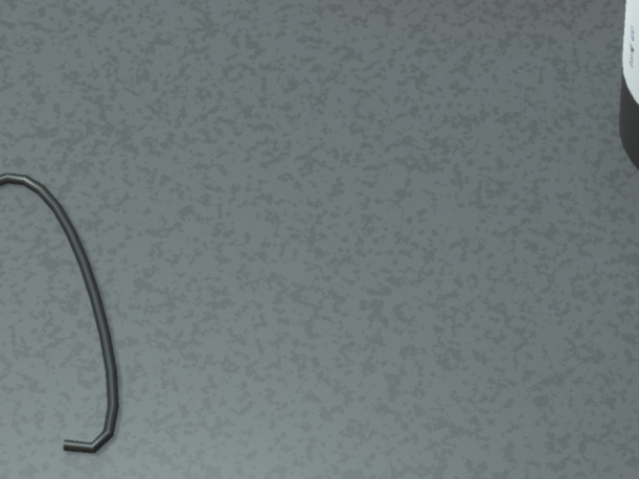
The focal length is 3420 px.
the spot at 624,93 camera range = 1.3 m
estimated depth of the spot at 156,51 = 1.4 m
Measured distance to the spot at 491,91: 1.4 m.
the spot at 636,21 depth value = 1.3 m
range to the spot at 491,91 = 1.4 m
